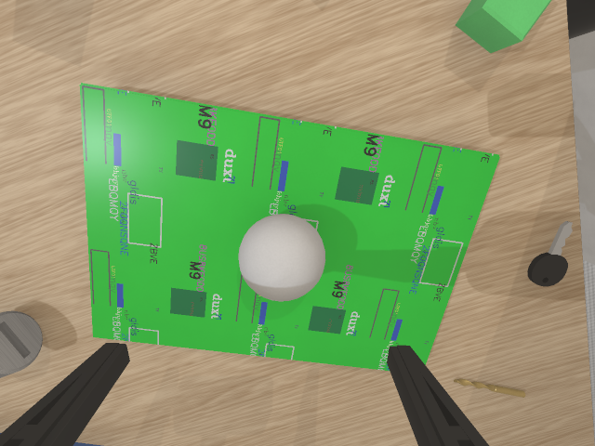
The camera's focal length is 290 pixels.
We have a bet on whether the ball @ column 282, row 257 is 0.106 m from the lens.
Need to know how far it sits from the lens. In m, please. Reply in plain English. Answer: Somewhere near 0.124 m.
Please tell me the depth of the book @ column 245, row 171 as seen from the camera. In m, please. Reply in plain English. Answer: 0.154 m.
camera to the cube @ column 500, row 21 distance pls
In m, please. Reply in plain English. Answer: Its depth is about 0.132 m.
